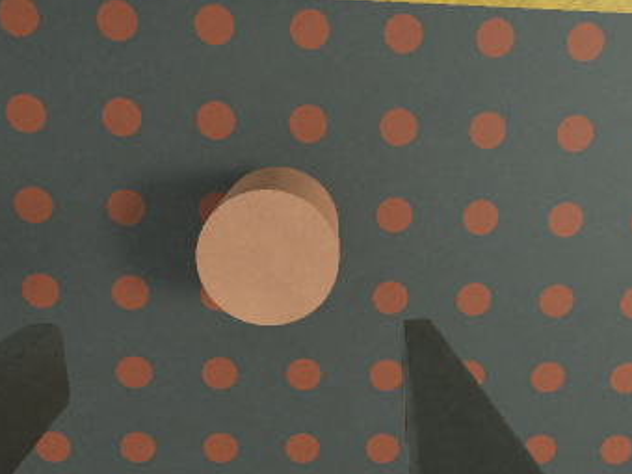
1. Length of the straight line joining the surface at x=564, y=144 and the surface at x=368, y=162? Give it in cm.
7.5 cm
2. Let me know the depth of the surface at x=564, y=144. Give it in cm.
25.8 cm
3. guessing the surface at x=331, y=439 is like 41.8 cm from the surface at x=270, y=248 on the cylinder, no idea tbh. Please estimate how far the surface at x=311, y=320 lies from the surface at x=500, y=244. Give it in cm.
8.1 cm
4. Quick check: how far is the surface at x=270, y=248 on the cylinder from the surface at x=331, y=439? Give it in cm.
10.7 cm
